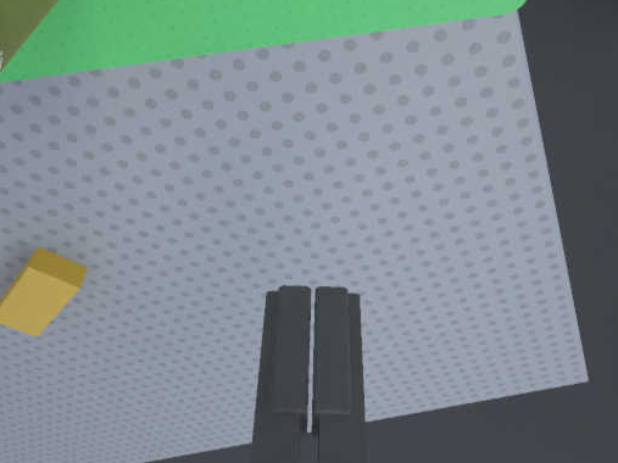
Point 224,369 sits 567 millimeters from the camera.
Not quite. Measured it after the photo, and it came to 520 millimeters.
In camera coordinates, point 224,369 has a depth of 520 millimeters.
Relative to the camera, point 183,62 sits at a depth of 278 millimeters.
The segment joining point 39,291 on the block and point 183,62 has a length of 222 millimeters.
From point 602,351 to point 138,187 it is 1633 millimeters.
